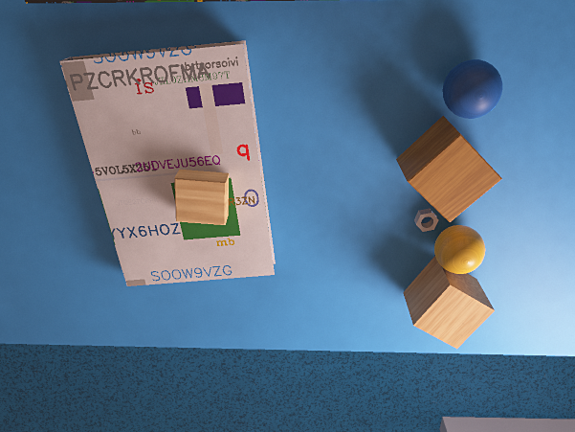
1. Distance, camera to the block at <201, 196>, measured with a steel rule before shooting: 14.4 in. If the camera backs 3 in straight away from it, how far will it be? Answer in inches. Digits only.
17.4
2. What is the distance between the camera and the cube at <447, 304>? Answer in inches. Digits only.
15.4
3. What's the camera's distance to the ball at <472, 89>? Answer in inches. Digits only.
12.9
